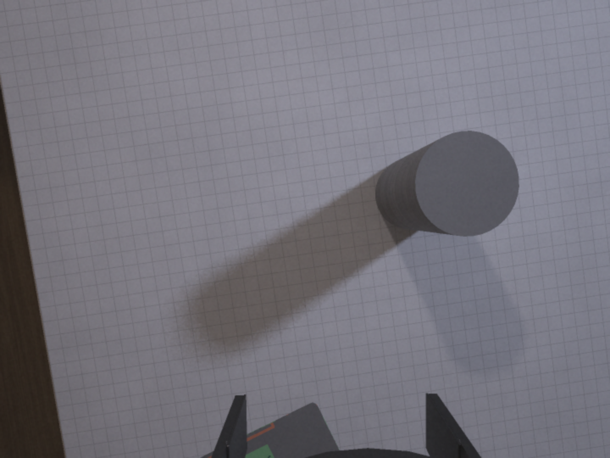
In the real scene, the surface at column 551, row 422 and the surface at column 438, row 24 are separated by 24.9 cm, point to point.
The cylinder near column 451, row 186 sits 16 cm from the camera.
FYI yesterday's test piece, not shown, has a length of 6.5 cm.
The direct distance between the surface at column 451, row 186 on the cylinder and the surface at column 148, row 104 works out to 17.3 cm.
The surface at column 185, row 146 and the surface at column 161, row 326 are 10.6 cm apart.
